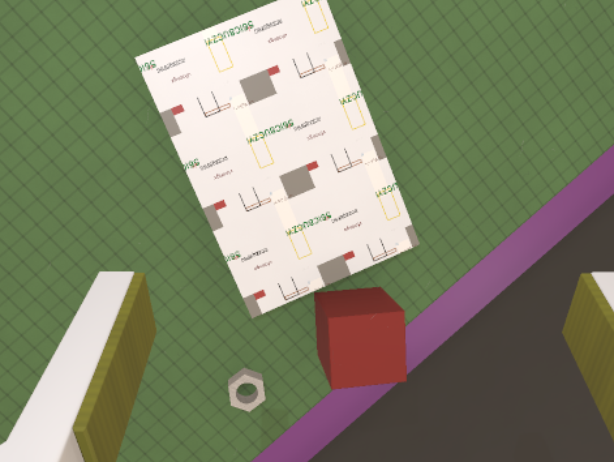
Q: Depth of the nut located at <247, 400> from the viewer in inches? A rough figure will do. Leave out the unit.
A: 18
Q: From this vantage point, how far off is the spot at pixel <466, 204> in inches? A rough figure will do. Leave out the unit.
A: 18
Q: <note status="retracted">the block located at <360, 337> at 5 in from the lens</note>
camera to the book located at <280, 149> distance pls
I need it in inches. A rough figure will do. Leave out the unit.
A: 16
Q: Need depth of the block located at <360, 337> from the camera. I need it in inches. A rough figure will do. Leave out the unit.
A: 15
